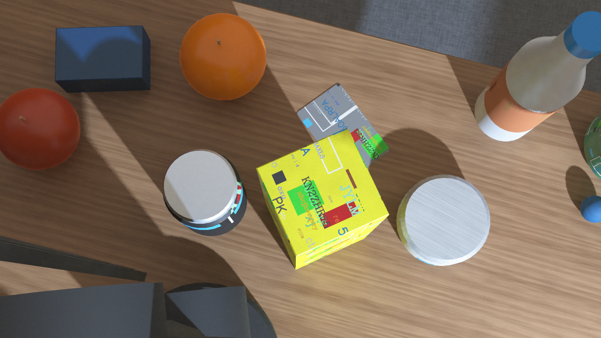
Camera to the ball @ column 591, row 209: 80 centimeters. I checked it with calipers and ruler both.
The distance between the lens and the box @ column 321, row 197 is 60 centimeters.
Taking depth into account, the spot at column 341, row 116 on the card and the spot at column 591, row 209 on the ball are 28 centimeters apart.
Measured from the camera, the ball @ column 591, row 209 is 80 centimeters away.
